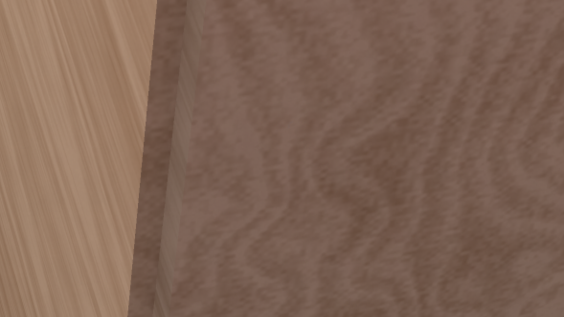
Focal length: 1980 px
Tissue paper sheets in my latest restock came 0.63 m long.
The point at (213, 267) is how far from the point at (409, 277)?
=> 0.03 m
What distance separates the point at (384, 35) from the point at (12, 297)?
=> 0.154 m
